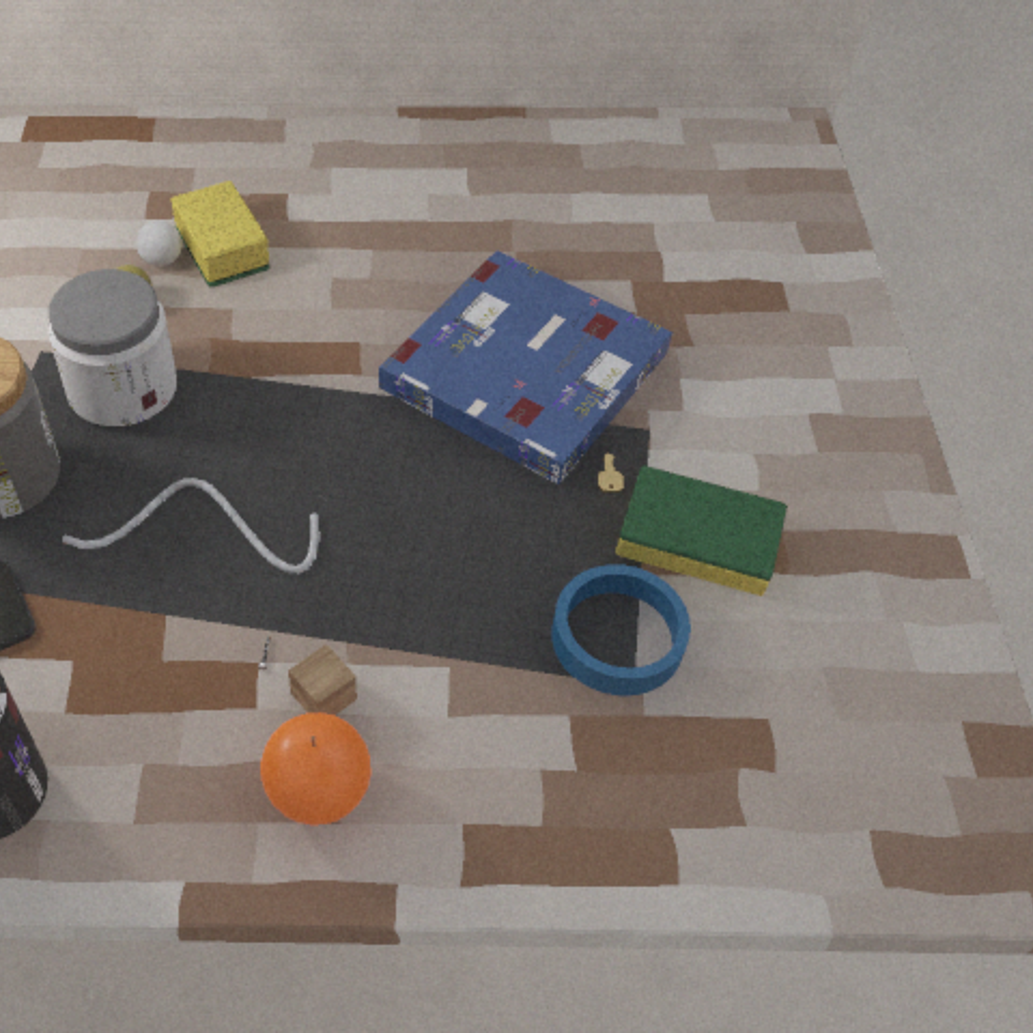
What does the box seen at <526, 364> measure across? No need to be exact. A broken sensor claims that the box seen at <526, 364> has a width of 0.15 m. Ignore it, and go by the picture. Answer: 0.17 m.
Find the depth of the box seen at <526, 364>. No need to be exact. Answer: 1 m.
